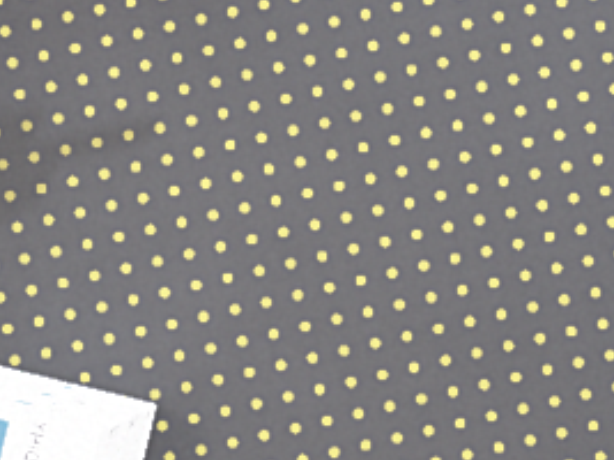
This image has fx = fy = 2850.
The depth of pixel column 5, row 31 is 115 centimeters.
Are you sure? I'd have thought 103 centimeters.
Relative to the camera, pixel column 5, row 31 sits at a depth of 115 centimeters.
